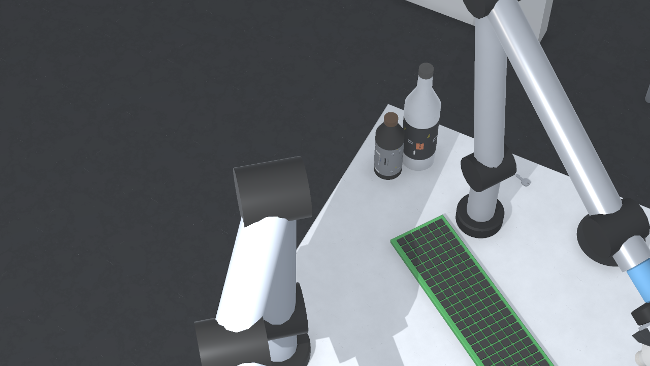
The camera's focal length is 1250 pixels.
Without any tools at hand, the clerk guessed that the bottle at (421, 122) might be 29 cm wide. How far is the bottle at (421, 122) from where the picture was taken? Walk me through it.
Physical size ≈ 7.4 cm
Edge pixels: (404, 114), (439, 118)
Size in pixels = √((439 - 404)² + (118 - 114)²) = 35 px
Depth = focal length × physical size / size in pixels = 1250 × 7.4 / 35 = 264.3 cm
